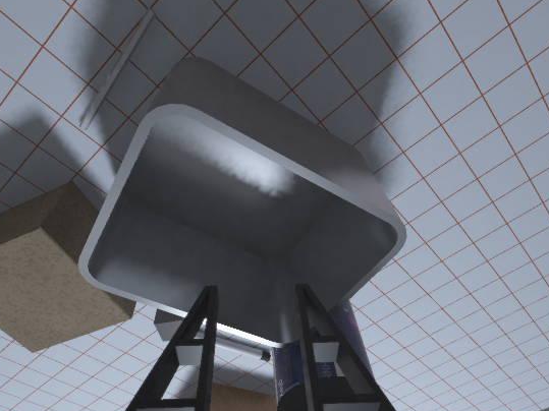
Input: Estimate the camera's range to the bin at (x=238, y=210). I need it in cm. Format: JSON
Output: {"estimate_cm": 27}
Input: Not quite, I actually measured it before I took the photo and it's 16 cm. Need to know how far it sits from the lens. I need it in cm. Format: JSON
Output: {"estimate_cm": 16}
